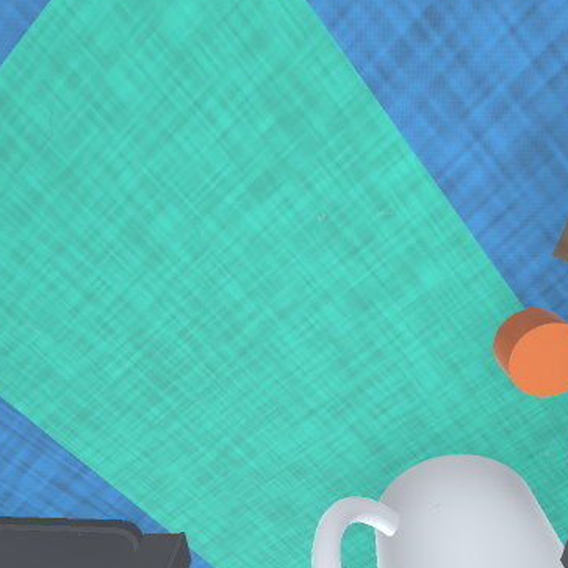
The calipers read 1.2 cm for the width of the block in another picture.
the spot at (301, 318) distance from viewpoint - 17.4 cm
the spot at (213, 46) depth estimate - 15.7 cm
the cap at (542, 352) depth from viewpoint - 14.3 cm
